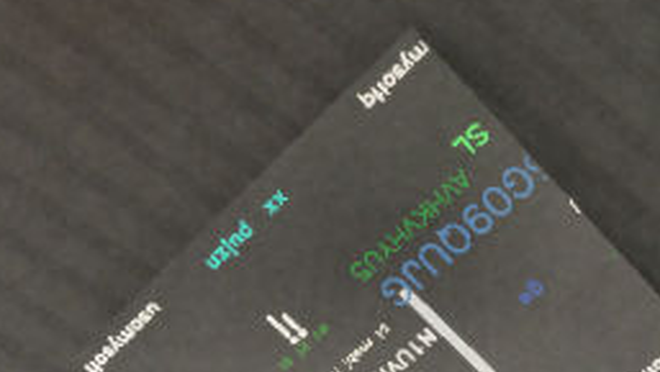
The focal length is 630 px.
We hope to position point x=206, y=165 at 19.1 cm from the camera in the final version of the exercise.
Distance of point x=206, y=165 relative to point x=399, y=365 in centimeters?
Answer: 9 cm
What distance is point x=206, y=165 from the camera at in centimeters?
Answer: 21.5 cm
